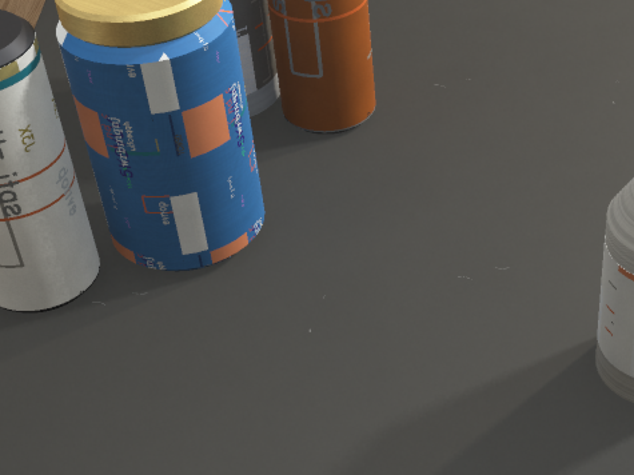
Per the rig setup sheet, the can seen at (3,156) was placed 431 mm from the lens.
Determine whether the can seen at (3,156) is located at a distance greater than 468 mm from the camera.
no
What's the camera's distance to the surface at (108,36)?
approximately 422 mm
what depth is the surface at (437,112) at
approximately 567 mm
